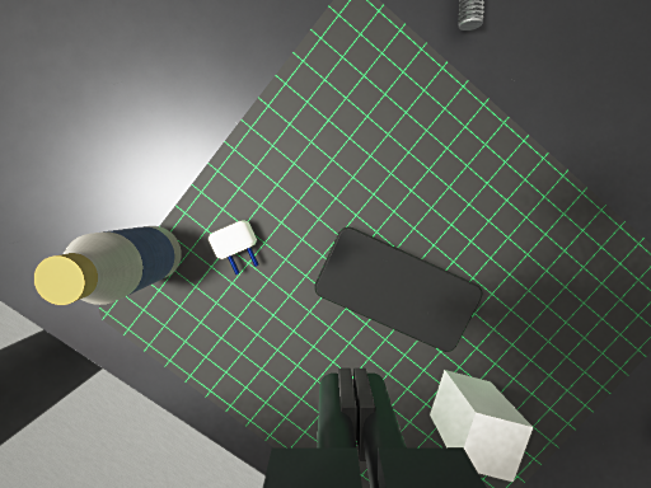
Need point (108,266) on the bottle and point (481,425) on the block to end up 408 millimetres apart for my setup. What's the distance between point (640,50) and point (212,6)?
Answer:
380 millimetres
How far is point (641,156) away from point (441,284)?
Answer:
217 millimetres
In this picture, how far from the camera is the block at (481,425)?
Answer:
277 millimetres
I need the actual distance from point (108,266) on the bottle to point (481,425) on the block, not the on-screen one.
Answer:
297 millimetres
